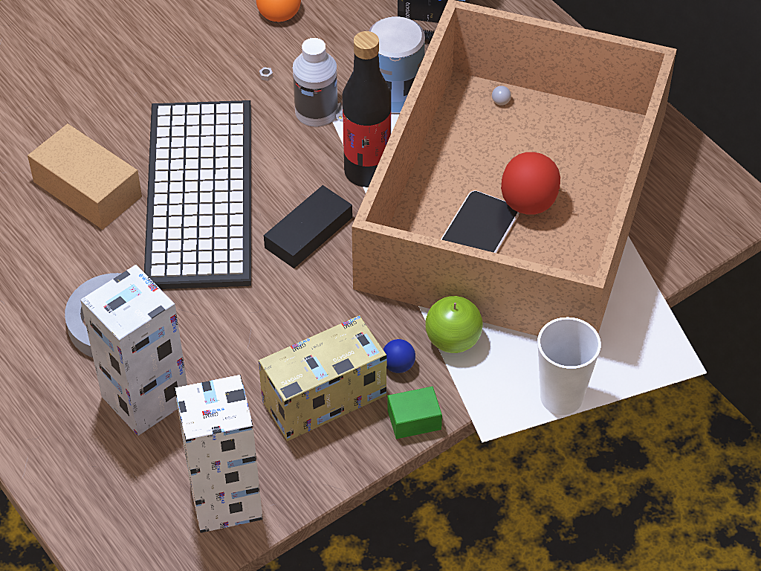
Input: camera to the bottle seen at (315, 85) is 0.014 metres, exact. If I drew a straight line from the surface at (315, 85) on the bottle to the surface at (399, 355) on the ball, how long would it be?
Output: Roughly 0.41 metres.
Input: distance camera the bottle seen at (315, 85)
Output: That 0.014 metres doesn't fit this picture. I'd estimate 2.3 metres.
